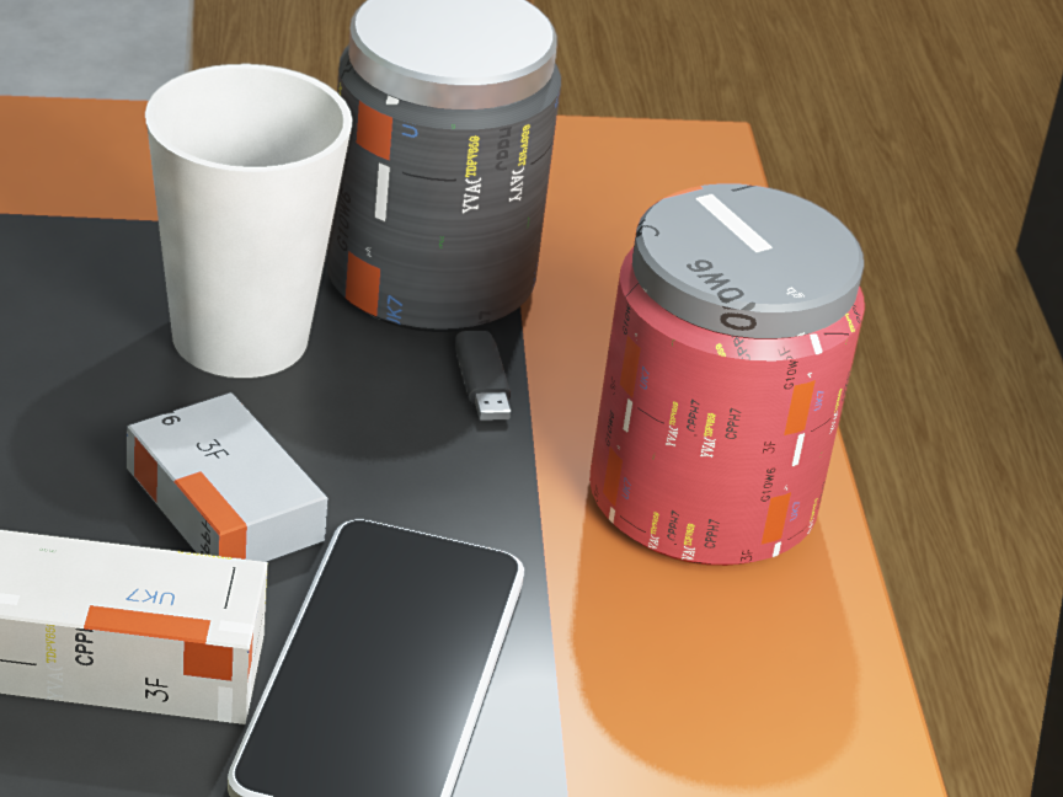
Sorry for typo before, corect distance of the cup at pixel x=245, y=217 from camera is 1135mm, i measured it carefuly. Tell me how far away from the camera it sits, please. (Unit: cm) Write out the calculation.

Distance from the camera = 113.5 cm (from the question)
Answer: 113.5 cm
